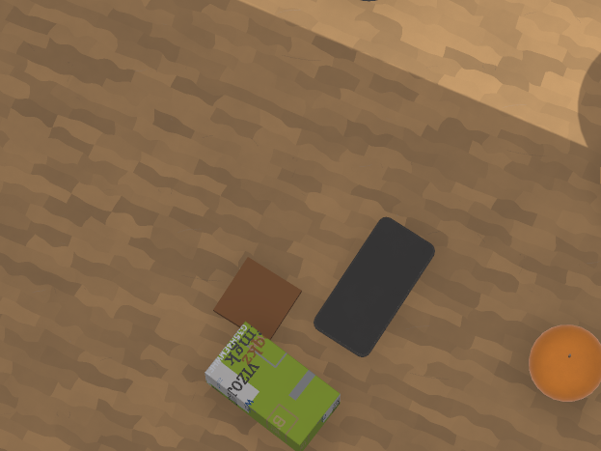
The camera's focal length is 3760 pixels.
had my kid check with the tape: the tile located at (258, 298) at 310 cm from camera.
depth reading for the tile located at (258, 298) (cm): 310
